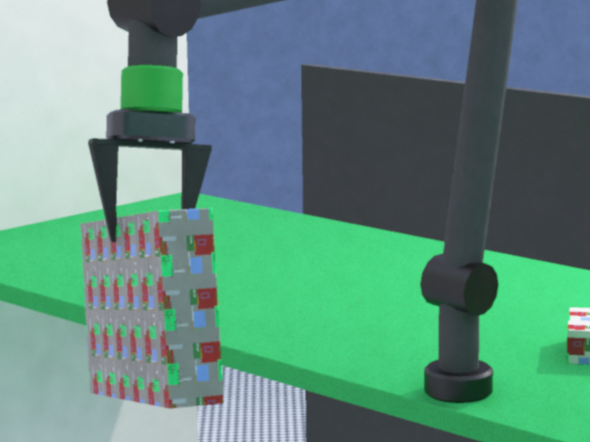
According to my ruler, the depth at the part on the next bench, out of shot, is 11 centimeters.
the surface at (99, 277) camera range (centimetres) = 178
